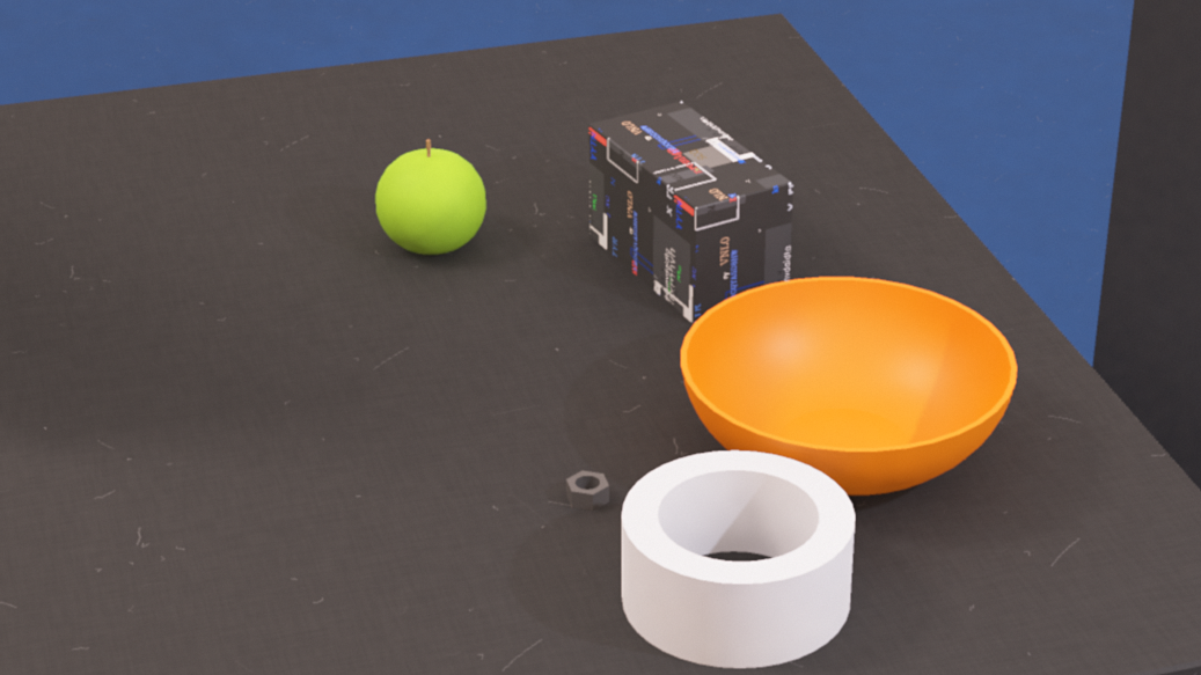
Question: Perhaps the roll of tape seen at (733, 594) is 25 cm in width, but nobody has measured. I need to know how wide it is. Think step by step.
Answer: Distance ≈ 118.2 cm
Endpoints: (622, 559), (851, 559)
Size in pixels = 851 − 622 = 229 px
Focal length ≈ 2560 px
True size = distance × size in pixels / focal length = 118.2 × 229 / 2560 = 10.6 cm
